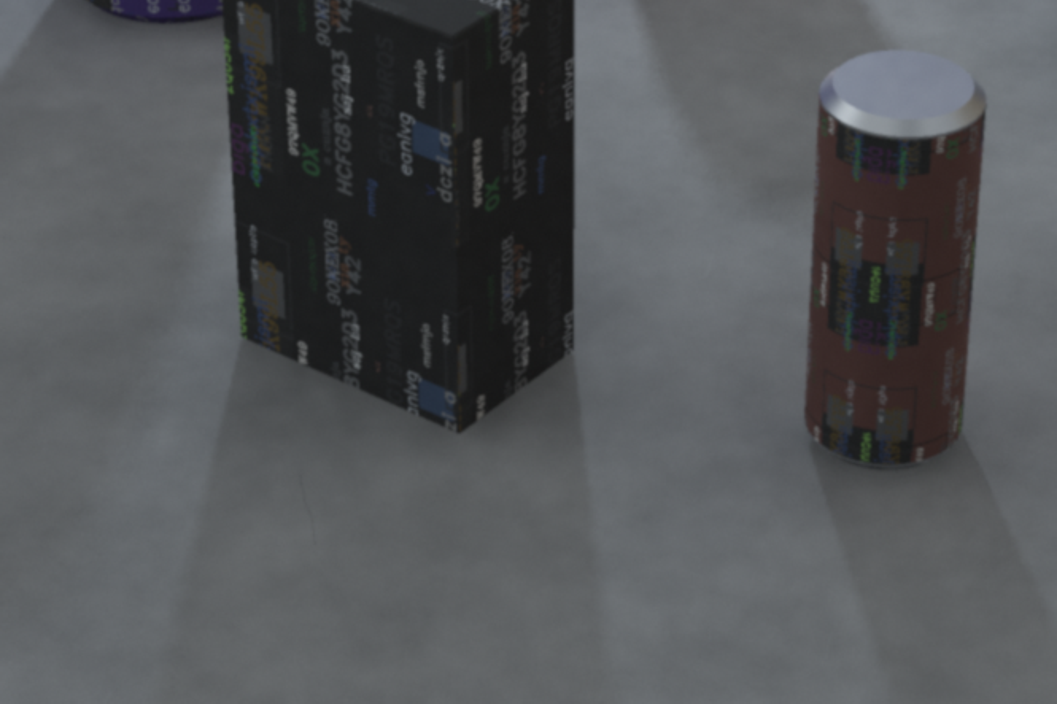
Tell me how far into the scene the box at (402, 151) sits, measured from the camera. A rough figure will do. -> It's roughly 1.12 m from the lens.
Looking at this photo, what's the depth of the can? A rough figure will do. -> Roughly 1.11 m from the viewpoint.
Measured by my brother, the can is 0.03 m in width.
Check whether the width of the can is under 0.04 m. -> yes
